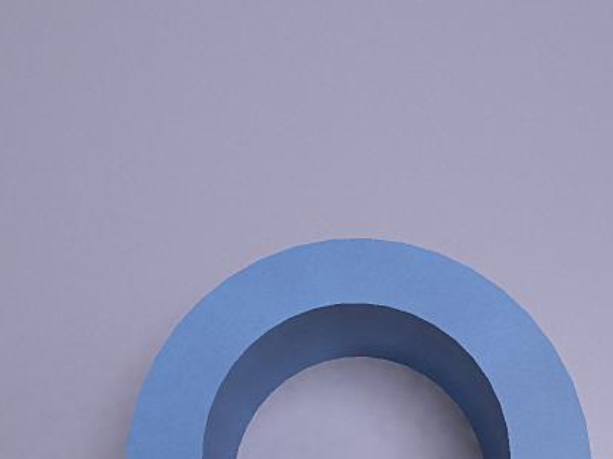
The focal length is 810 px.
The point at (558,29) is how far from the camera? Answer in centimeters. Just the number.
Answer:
30.9
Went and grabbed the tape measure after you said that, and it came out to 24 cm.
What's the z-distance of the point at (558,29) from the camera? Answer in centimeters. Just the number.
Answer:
24
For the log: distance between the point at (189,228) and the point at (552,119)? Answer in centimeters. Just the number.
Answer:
10.6
